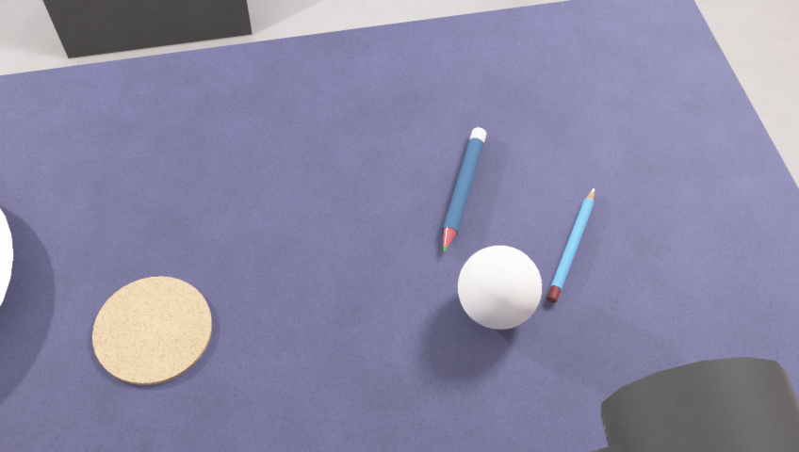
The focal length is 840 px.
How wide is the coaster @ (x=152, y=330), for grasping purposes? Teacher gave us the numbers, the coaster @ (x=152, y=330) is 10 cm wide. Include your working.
Physical size = 10.0 cm (given)
So the width is 10.0 cm.
